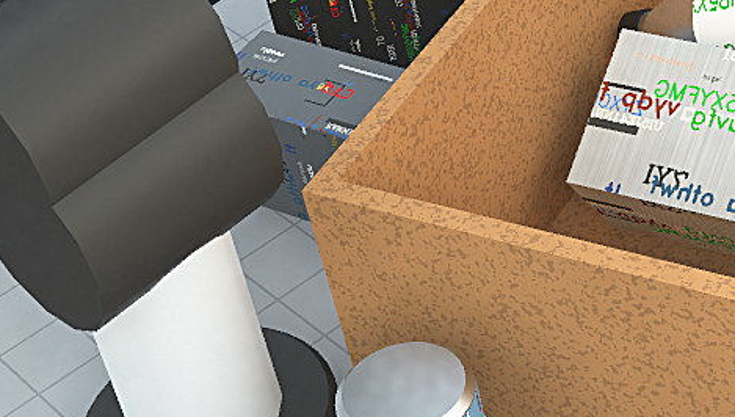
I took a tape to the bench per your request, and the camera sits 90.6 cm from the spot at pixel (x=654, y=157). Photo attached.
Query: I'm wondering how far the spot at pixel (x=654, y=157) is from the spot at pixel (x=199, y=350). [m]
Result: ~0.197 m
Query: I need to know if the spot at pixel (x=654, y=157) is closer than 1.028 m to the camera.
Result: yes
